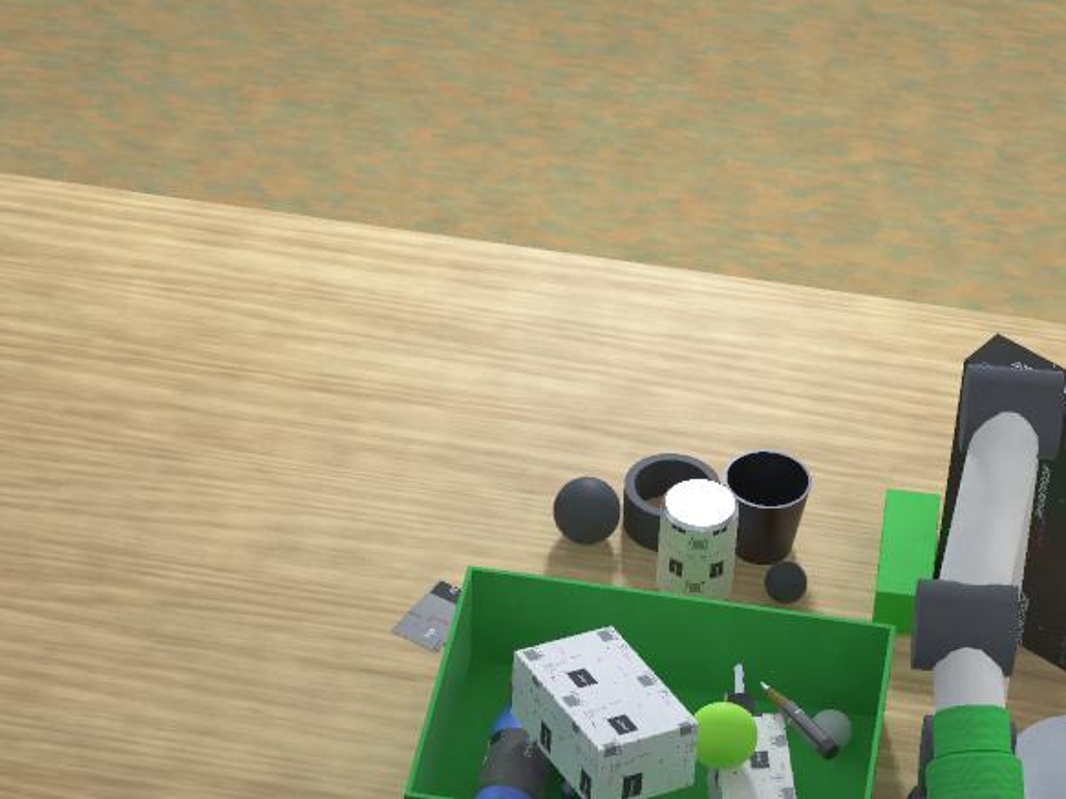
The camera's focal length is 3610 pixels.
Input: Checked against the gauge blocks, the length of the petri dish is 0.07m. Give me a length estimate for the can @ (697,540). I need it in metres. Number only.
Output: 0.11
